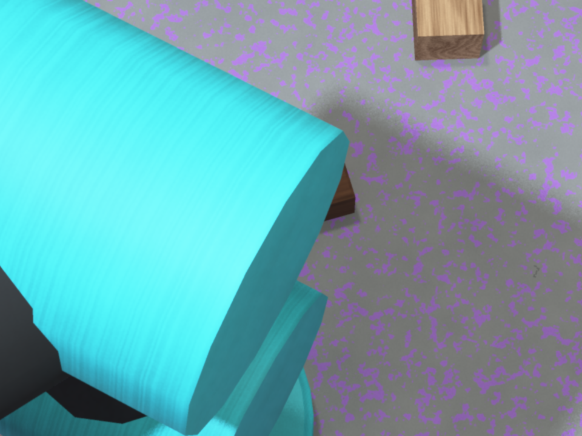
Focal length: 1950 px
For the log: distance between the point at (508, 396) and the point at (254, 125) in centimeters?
37.7 centimetres
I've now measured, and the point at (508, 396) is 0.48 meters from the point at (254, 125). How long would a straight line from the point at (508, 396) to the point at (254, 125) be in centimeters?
48 centimetres
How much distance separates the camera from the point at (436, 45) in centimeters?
117.4 centimetres
